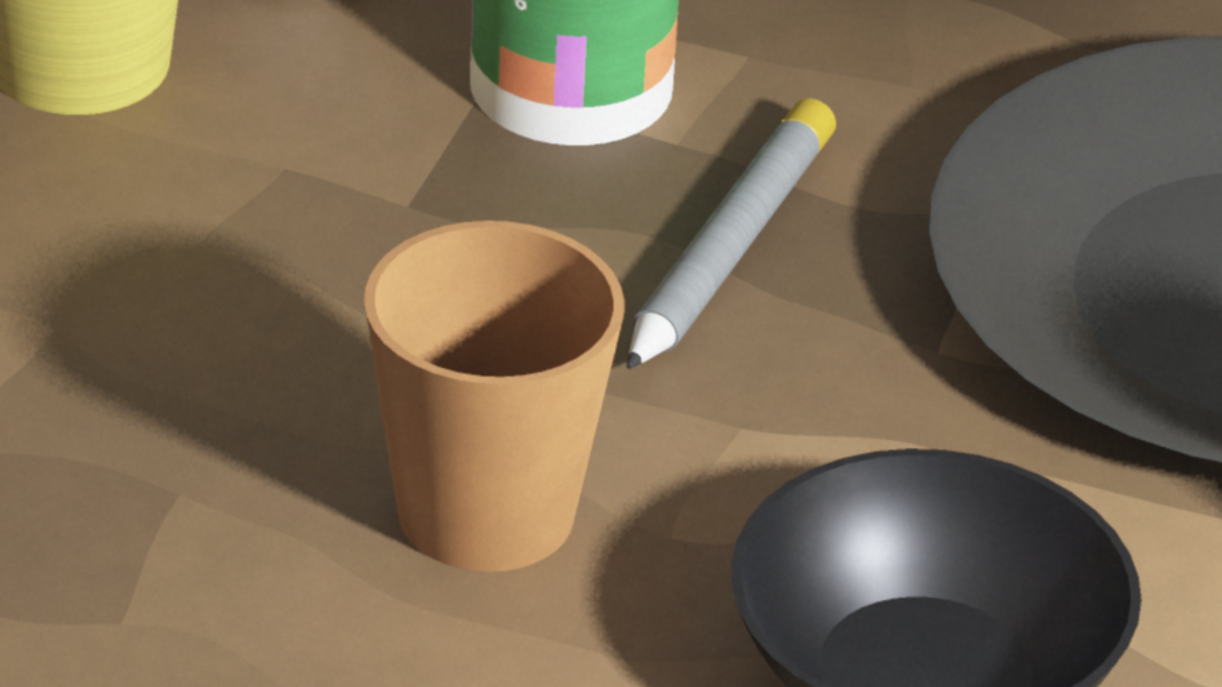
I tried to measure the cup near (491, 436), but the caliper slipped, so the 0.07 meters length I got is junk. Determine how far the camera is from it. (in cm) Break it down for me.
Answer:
True size ≈ 10.2 cm
Edges: (481, 221), (535, 561)
Size in pixels = √((535 - 481)² + (561 - 221)²) = 344 px
Focal length ≈ 5260 px
Depth = focal length × true size / size in pixels = 5260 × 10.2 / 344 = 156.0 cm
